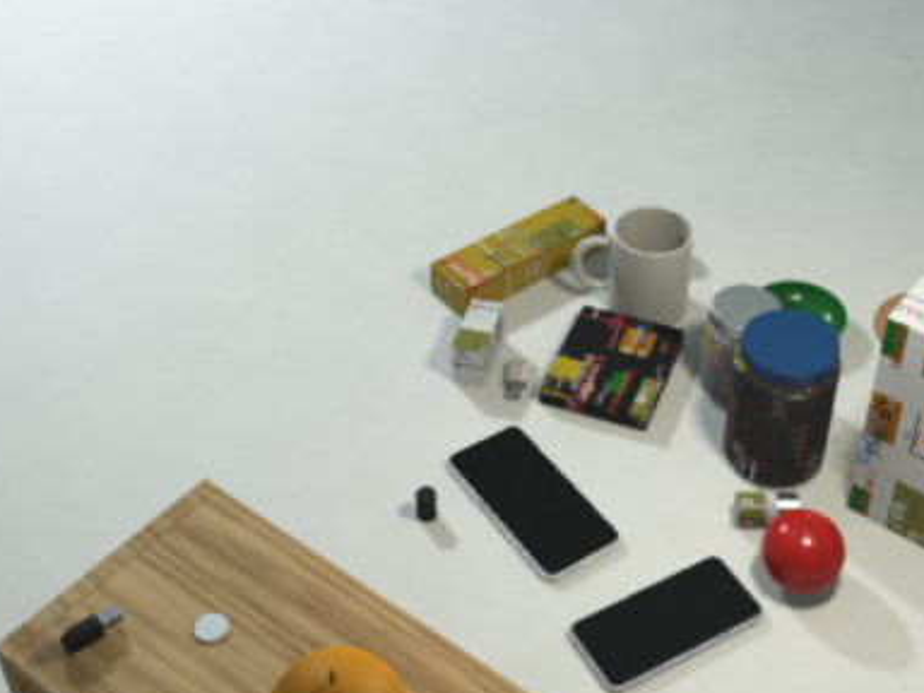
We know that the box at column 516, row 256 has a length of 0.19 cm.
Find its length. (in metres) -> 0.19 cm can't be right. It looks like about 0.19 m.
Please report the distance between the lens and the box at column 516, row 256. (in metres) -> Roughly 1.4 m
